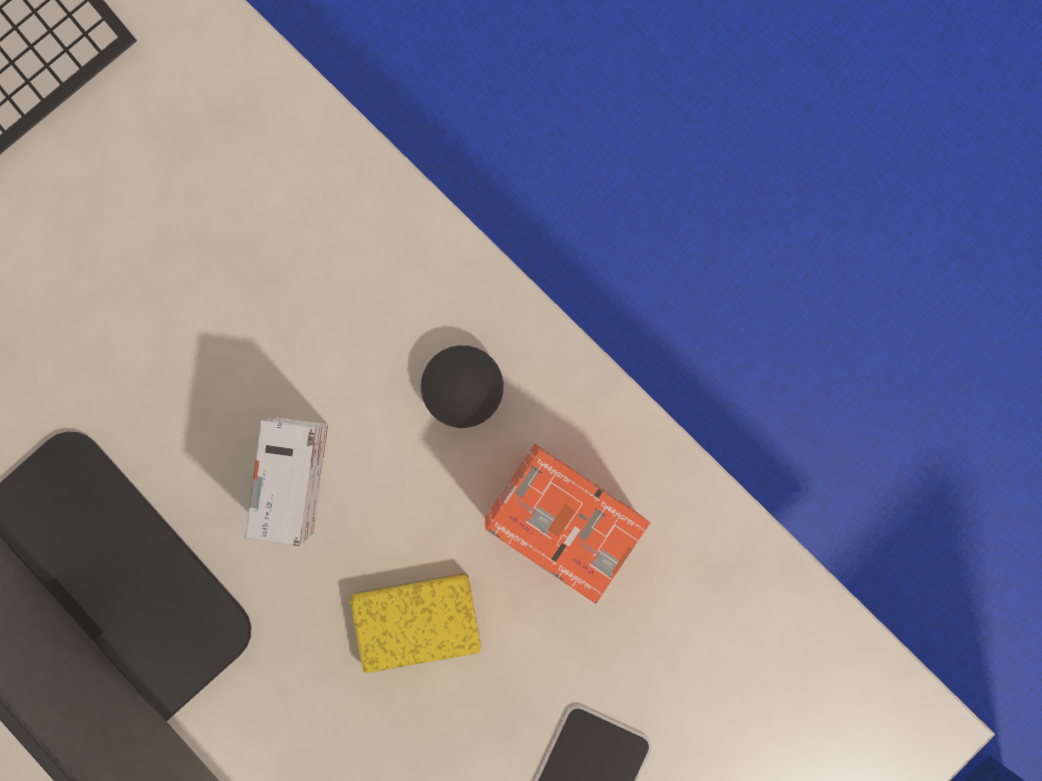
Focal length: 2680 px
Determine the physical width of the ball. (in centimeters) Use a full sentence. In reality, the ball is 6cm wide.
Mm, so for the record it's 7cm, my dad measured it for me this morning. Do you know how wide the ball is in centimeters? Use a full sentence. The physical width of the ball comes out to 7cm.
